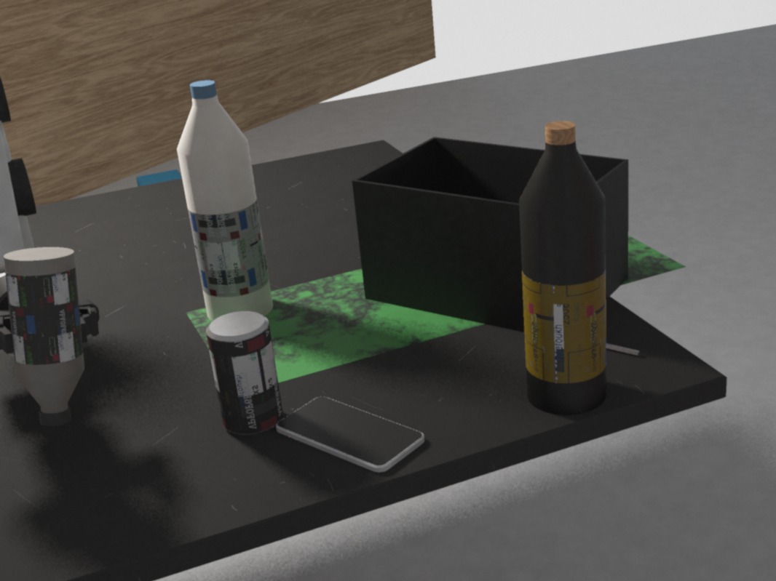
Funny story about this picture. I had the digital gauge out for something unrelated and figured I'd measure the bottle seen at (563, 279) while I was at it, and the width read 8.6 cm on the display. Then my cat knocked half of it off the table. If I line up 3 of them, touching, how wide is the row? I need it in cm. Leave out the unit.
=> 25.8
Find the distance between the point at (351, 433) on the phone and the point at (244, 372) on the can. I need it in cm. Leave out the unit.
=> 13
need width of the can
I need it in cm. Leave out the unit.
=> 6.4
